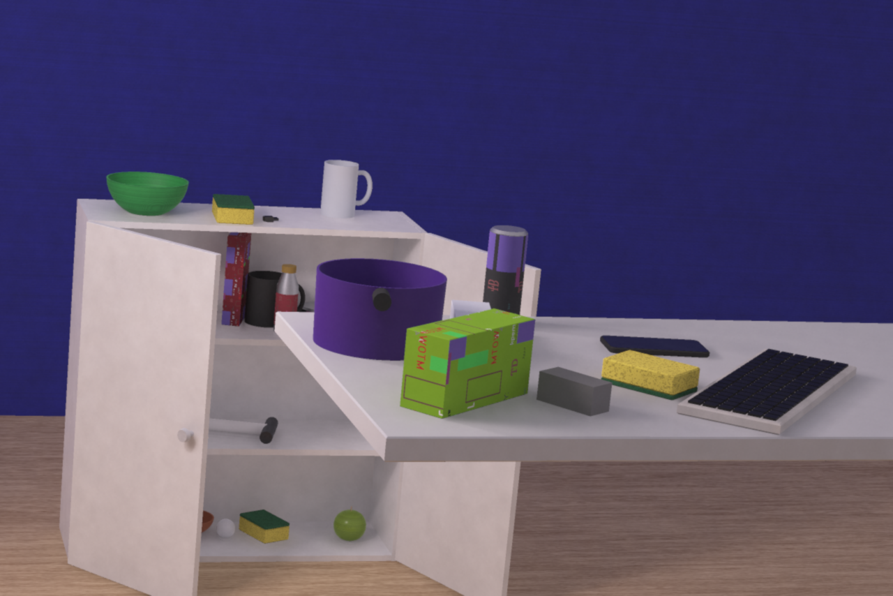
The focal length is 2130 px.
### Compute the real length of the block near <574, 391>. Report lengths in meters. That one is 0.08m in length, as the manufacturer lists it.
0.08m end to end.

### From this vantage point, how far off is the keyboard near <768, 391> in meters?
It's 2.37m away.

